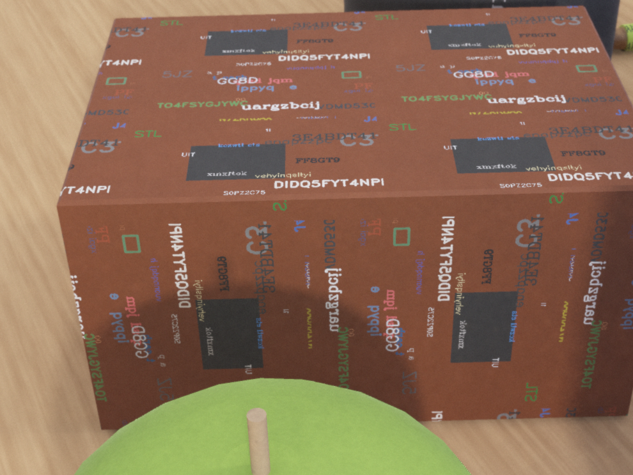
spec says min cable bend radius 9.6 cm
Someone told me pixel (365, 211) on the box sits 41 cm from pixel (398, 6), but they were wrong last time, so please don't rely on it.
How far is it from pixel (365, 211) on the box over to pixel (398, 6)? 11.6 cm
